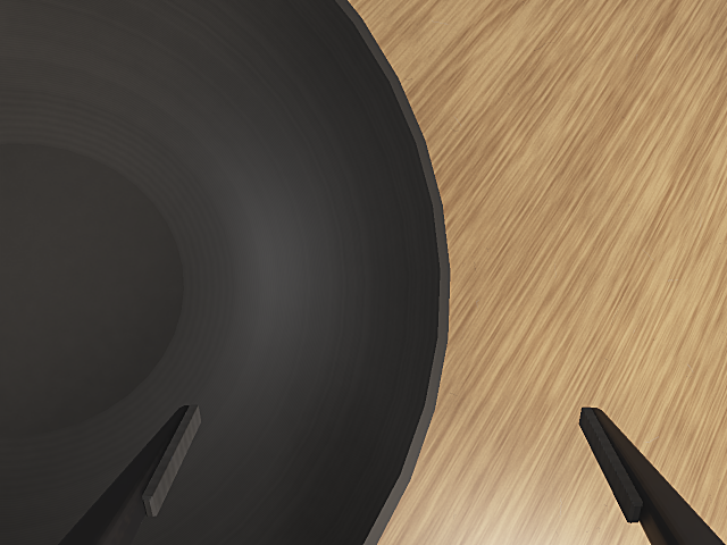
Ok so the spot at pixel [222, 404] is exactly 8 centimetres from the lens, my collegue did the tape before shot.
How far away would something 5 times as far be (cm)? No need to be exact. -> That would be 40 centimetres.
